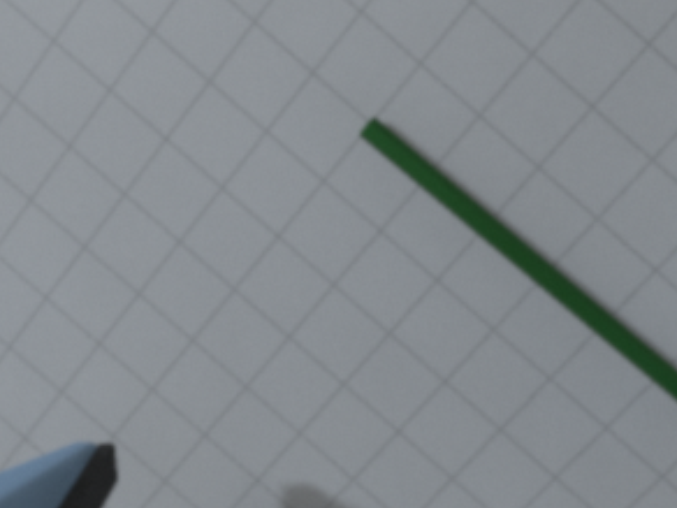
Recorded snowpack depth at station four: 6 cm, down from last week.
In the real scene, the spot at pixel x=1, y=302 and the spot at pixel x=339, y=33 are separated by 6 cm, point to point.
